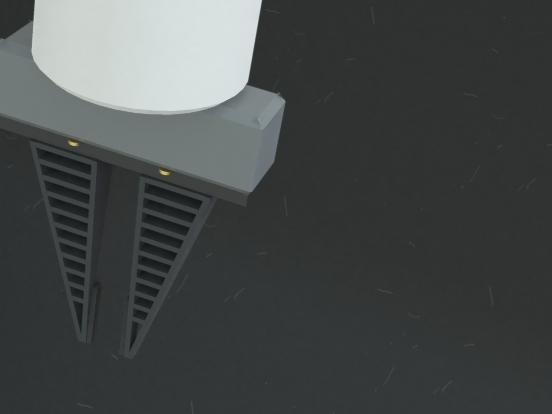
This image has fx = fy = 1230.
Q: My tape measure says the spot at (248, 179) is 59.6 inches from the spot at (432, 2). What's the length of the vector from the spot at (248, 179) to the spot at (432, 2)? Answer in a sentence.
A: It's 59.6 inches, as stated.
